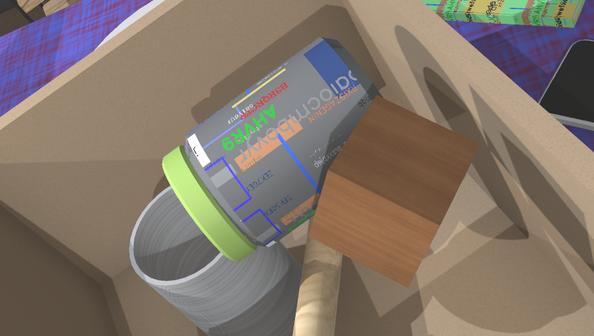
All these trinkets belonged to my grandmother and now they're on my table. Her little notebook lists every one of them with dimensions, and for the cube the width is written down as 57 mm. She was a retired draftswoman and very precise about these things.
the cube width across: 57 mm
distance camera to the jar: 451 mm
